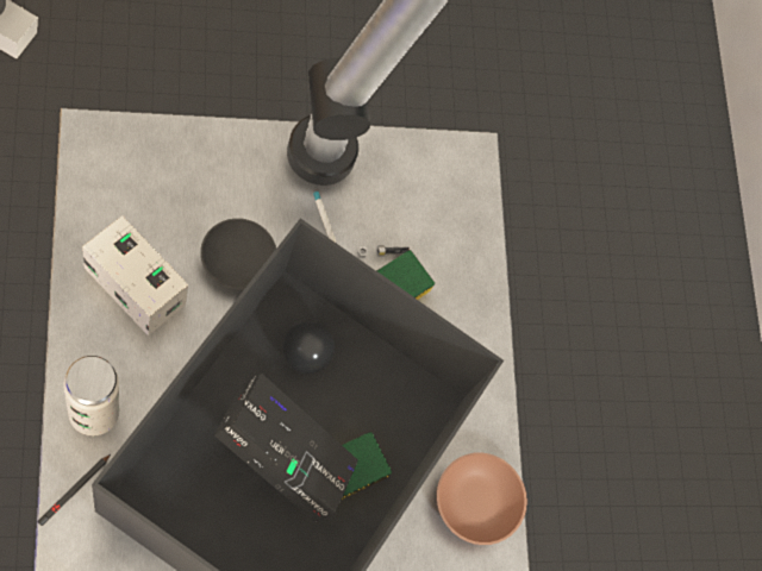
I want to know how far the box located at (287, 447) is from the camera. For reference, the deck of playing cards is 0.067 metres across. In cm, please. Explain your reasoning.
True span ≈ 9.3 cm
Edge pixels: (263, 478), (313, 420)
Apparent span = √((313 − 263)² + (478 − 420)²) = 77 px
Focal length ≈ 1260 px
Depth = focal length × true span / apparent span = 1260 × 9.3 / 77 = 152.2 cm
